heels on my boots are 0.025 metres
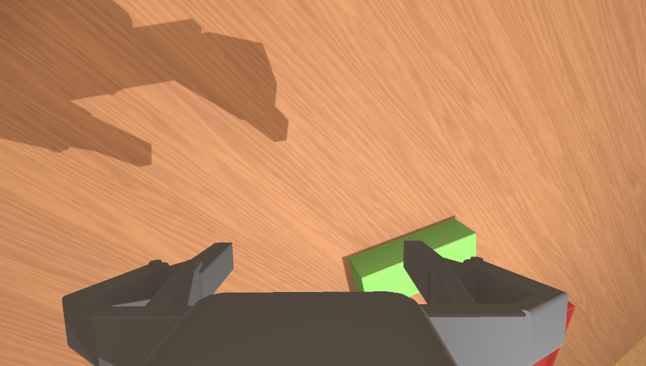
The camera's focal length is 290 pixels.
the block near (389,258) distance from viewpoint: 0.303 metres
